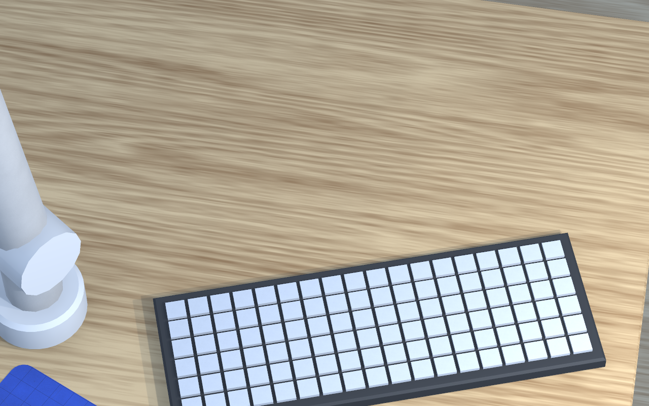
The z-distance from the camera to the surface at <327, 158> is 194 cm.
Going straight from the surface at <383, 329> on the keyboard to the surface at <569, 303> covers 16 cm.
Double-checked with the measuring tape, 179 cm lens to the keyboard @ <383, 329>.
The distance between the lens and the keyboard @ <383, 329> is 179 cm.
